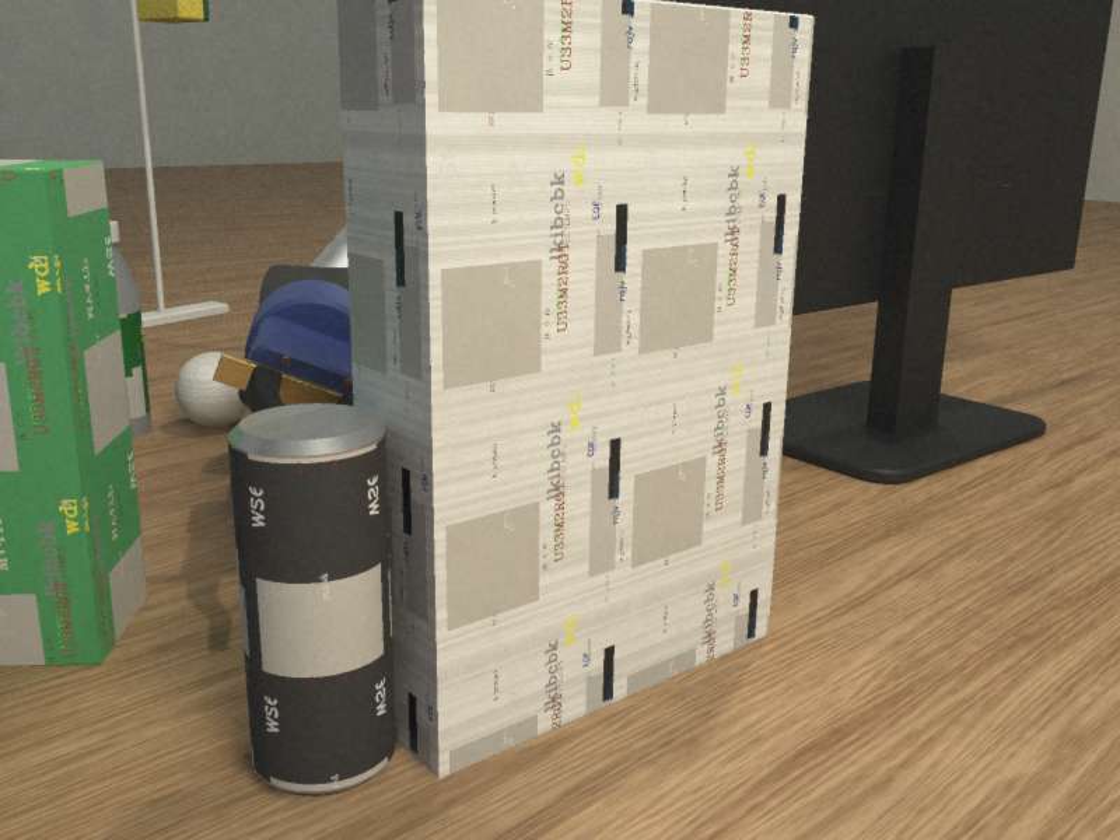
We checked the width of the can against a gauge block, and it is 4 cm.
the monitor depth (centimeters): 59
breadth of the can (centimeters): 4
